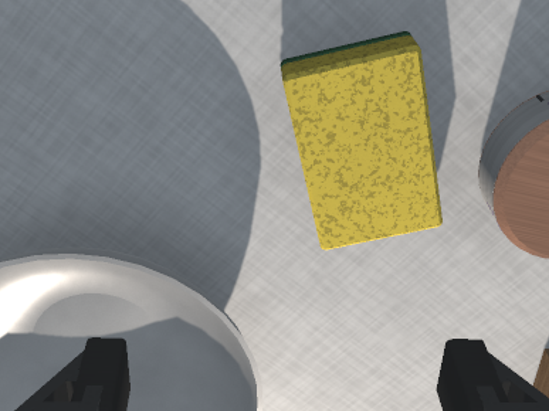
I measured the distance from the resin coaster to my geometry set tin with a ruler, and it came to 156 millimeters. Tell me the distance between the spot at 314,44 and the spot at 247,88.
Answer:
About 39 millimeters.
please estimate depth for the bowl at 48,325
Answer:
About 428 millimeters.
